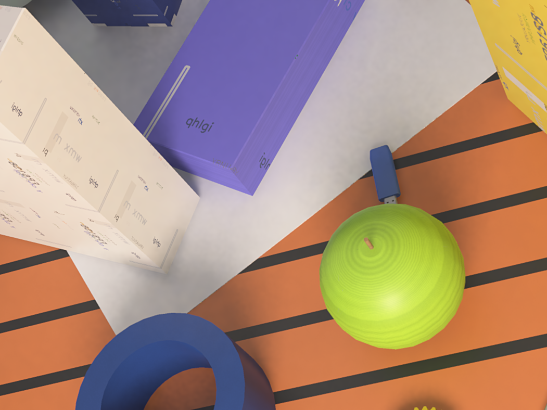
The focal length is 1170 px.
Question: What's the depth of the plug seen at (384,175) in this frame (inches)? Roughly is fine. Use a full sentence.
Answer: The z-distance from the camera to the plug seen at (384,175) is 29 inches.

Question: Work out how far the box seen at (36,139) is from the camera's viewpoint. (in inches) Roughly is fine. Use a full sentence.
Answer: The camera is separated from the box seen at (36,139) by 26 inches.

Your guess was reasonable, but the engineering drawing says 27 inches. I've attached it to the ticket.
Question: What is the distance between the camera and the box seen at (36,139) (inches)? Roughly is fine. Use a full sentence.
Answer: The depth of the box seen at (36,139) is 27 inches.

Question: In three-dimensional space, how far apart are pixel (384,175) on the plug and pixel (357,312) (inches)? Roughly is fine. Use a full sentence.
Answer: The vector from pixel (384,175) on the plug to pixel (357,312) has a length of 6 inches.

